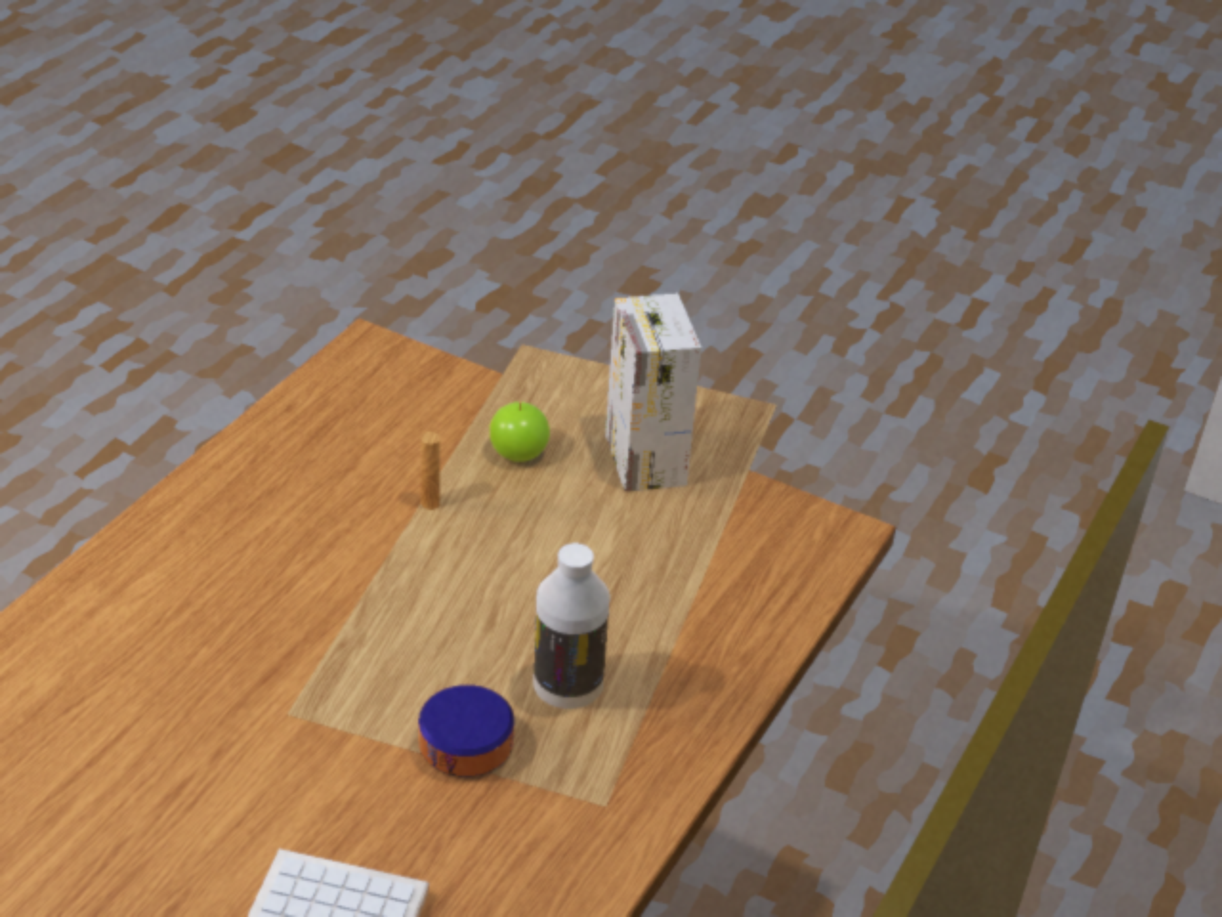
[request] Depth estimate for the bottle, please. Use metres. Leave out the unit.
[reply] 1.63
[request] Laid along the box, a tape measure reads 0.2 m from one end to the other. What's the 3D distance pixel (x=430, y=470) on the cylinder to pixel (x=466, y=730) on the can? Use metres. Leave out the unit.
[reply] 0.33
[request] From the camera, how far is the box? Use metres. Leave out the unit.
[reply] 1.84
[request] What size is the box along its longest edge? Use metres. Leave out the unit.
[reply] 0.2
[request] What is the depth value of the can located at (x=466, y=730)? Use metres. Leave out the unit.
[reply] 1.6
